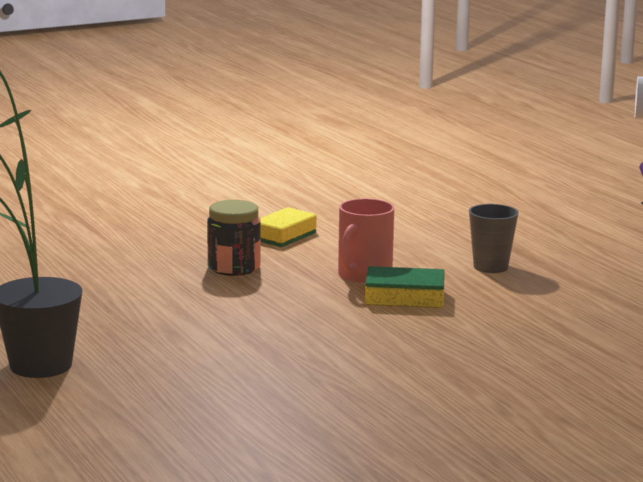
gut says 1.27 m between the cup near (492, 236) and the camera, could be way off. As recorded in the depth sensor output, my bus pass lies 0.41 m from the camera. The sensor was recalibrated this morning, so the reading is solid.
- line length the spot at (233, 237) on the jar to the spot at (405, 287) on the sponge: 0.27 m
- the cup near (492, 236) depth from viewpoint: 2.42 m
